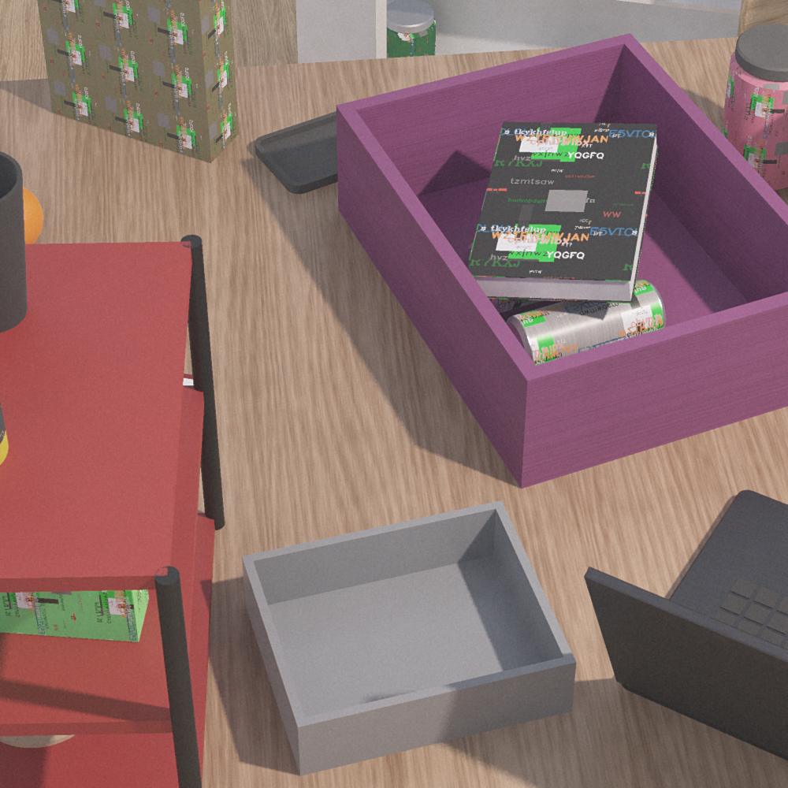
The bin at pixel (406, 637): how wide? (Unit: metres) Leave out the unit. 0.21
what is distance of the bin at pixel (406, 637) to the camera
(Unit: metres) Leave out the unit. 1.59
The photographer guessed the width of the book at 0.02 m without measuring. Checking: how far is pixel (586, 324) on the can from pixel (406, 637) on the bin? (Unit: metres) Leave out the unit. 0.35
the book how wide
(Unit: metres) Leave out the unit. 0.14
